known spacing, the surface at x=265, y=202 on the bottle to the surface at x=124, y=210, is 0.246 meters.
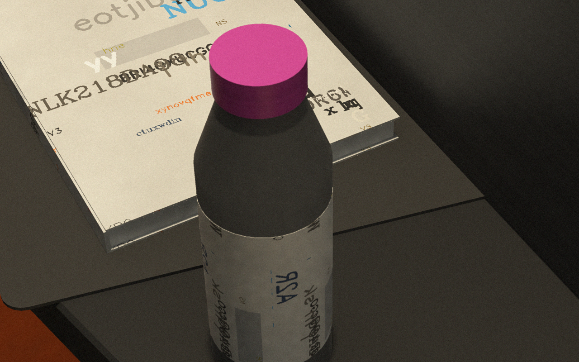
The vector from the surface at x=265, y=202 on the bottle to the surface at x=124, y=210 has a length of 0.246 meters.
